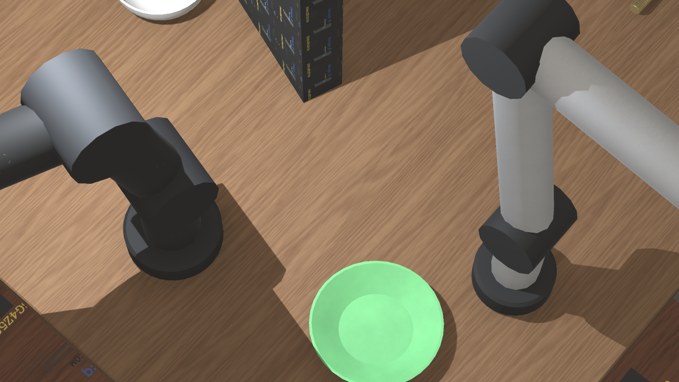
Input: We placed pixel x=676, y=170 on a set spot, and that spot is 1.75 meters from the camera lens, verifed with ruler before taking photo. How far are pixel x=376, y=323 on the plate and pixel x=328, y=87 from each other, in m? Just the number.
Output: 0.42
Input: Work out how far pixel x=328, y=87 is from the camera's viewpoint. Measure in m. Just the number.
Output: 2.51
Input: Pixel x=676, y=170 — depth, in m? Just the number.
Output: 1.75
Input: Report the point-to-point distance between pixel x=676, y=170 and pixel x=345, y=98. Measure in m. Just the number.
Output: 0.86
